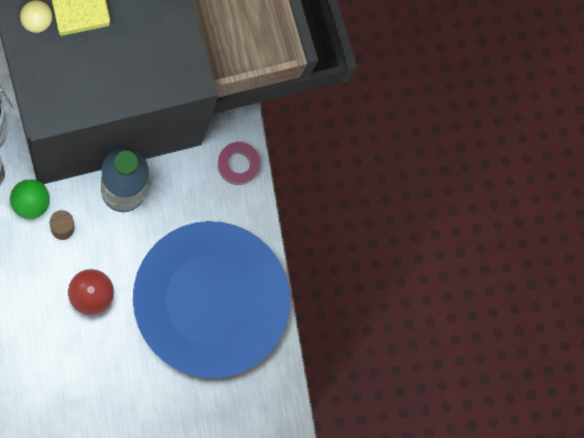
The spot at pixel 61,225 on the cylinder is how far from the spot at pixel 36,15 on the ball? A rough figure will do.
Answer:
0.3 m
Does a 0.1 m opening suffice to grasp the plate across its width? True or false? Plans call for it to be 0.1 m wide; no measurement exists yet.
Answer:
false
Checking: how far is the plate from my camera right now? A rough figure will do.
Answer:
2 m
